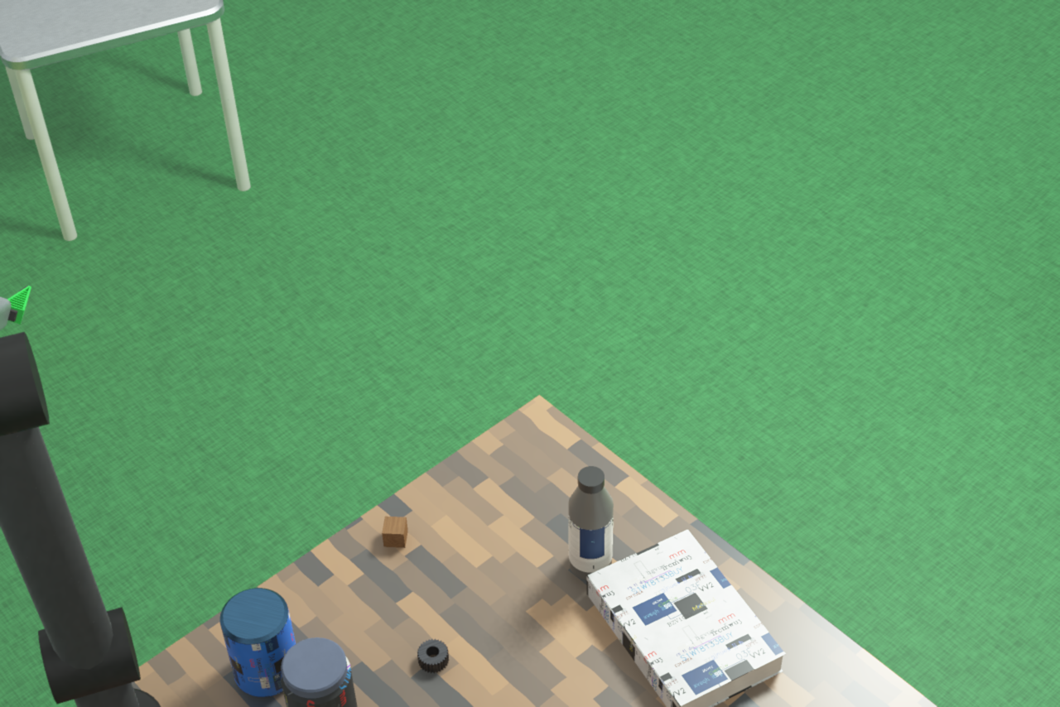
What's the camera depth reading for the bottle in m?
1.86 m
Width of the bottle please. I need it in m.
0.05 m
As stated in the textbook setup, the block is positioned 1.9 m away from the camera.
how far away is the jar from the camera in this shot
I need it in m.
1.67 m
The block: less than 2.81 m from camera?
yes
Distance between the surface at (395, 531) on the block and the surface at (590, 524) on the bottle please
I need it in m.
0.24 m
